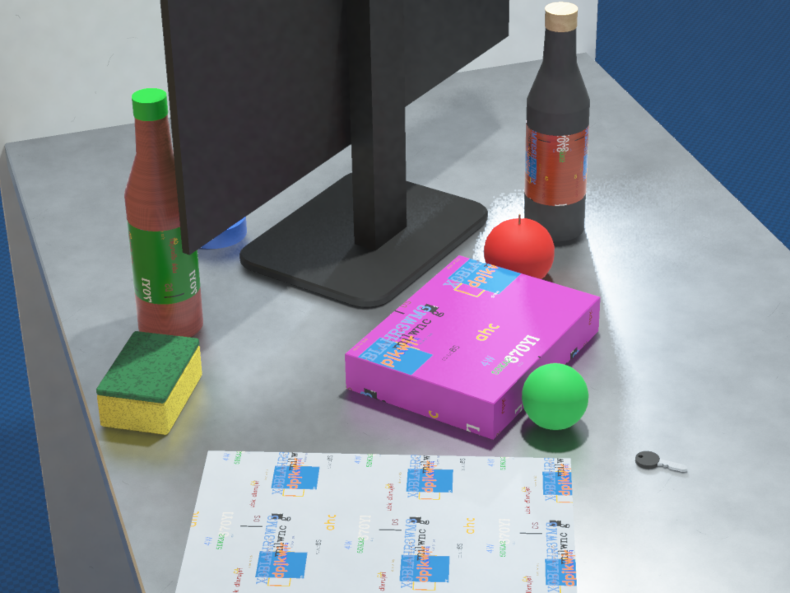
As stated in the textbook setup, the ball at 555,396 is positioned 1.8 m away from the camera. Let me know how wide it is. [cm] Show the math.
Depth ~ 180.0 cm, as given
Edges: (522, 396), (587, 396)
Size in the image = 587 - 522 = 65 px
Focal length ~ 1820 px
Physical size = depth * size in the image / focal length = 180.0 * 65 / 1820 = 6.4 cm
